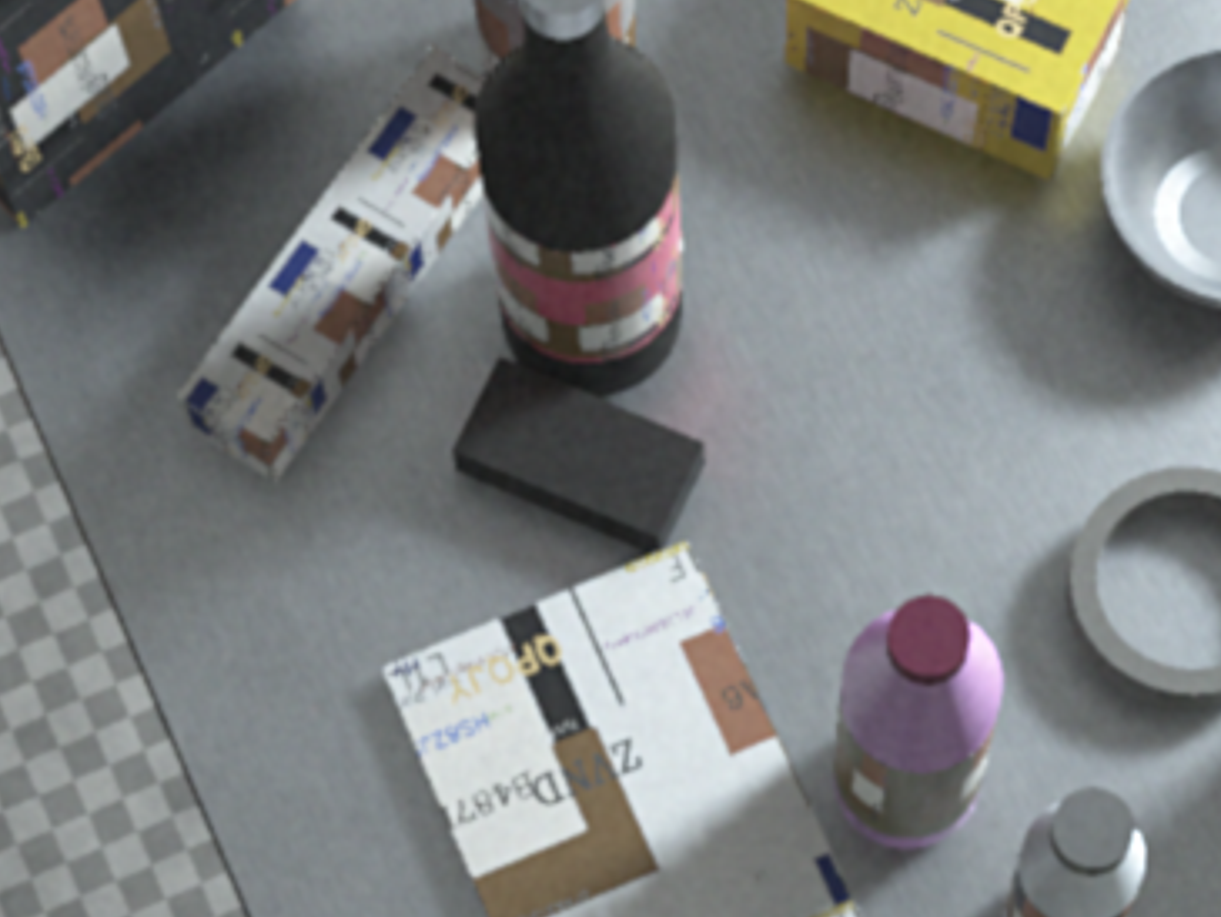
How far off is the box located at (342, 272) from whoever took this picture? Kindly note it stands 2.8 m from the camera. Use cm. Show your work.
Distance ≈ 280.0 cm (your figure)
Answer: 280.0 cm
